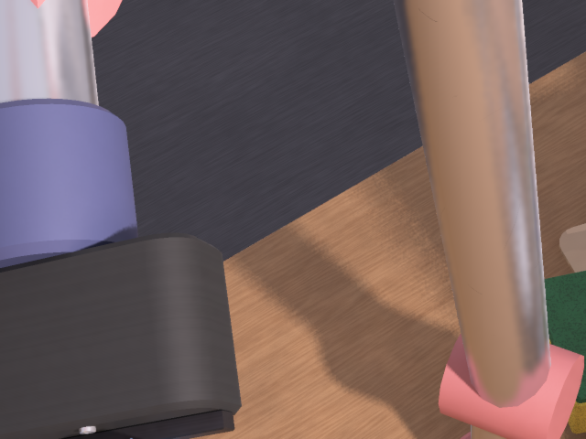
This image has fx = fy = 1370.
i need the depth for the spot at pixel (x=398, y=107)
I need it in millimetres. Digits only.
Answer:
2339
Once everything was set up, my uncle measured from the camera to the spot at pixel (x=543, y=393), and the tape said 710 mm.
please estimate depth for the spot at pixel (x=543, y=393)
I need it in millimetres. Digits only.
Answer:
710
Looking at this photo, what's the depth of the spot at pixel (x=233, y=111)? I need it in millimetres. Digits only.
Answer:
2301
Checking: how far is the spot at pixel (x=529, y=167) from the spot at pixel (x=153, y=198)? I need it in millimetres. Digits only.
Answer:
1663
